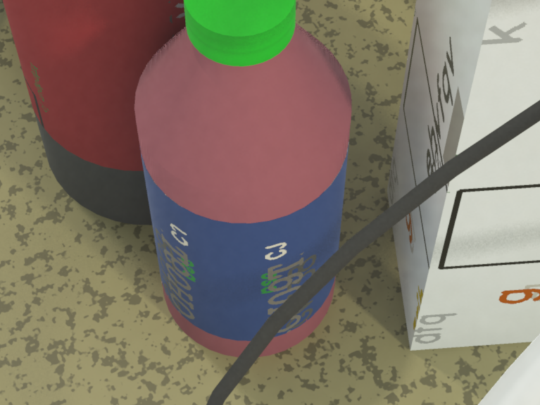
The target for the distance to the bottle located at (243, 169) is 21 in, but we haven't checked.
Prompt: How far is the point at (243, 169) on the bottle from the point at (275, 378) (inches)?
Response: around 4.9 in

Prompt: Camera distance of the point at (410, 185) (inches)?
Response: around 17.4 in

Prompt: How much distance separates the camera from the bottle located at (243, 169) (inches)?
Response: around 14.3 in

